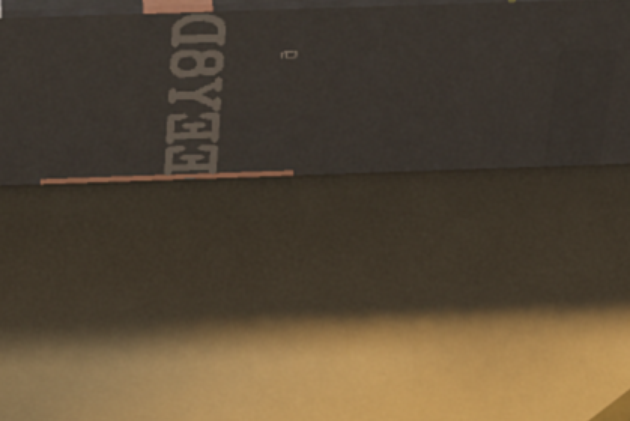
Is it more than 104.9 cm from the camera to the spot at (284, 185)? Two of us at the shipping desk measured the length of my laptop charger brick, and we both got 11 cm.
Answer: No.
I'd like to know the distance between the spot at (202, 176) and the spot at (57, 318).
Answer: About 3.7 cm.
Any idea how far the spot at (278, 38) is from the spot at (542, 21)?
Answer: About 4.1 cm.
